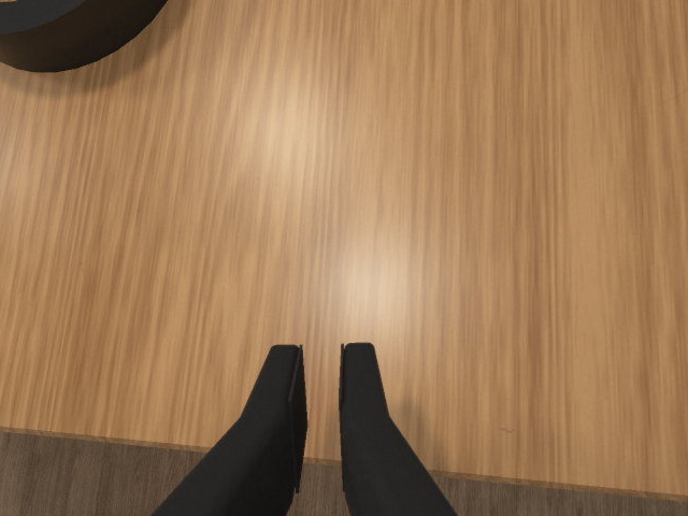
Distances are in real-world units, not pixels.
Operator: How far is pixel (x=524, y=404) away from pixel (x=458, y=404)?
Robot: 0.7 inches
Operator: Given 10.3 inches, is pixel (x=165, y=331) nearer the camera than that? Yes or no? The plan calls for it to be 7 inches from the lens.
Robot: yes
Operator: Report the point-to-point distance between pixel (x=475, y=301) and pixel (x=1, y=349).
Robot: 6.3 inches
